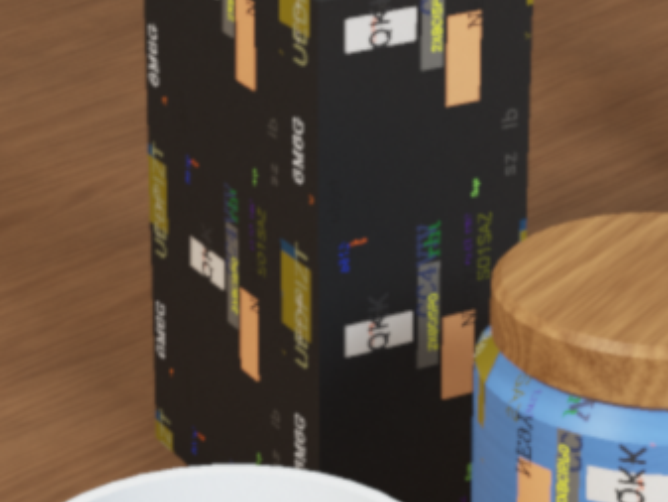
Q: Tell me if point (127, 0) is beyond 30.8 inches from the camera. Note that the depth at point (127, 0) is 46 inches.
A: yes
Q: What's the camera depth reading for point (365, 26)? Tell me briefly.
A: 26.9 inches from the camera.
